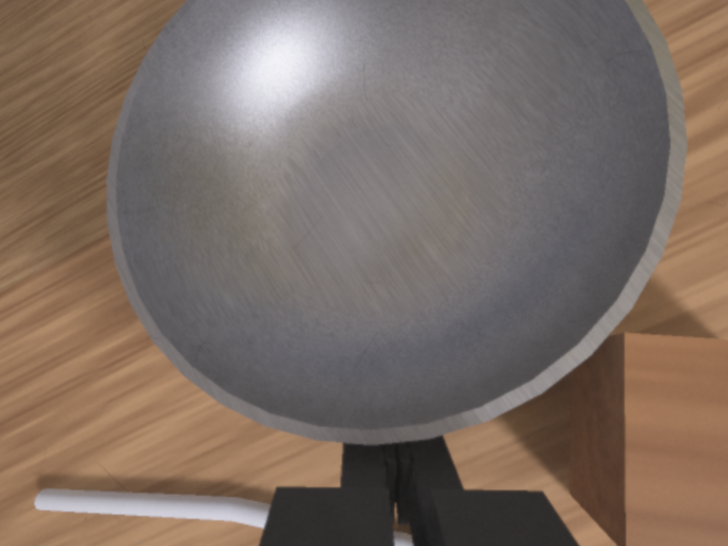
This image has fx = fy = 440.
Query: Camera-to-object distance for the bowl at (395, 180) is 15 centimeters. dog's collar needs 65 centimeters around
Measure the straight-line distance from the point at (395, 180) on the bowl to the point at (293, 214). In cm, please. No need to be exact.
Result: 4 centimeters
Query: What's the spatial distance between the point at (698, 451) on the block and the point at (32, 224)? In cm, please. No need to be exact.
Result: 23 centimeters
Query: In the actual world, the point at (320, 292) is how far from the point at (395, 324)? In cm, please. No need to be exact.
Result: 3 centimeters
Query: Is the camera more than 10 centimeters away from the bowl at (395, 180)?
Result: yes
